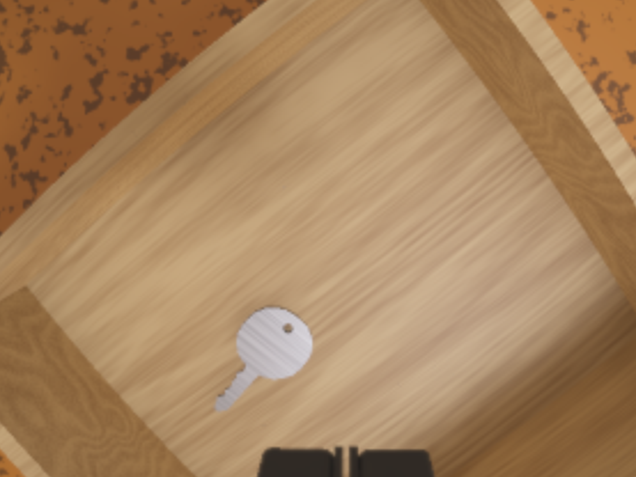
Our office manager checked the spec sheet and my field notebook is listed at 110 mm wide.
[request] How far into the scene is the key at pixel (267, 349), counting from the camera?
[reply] 240 mm
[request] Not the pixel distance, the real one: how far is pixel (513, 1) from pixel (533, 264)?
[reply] 116 mm
